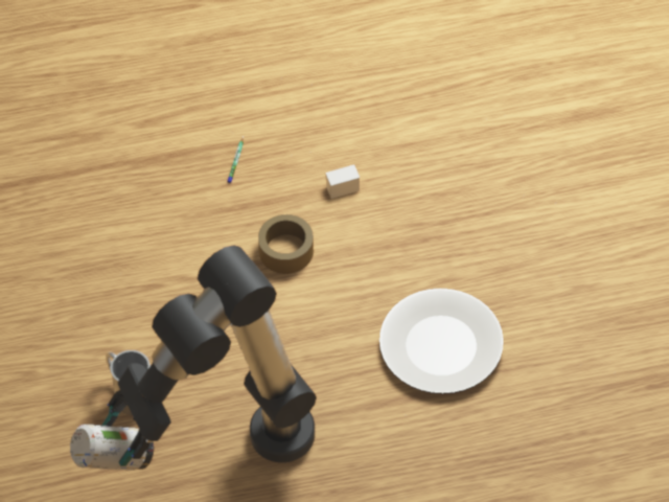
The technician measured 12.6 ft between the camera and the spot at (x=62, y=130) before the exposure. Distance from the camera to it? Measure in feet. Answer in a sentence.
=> It's 12.6 ft.
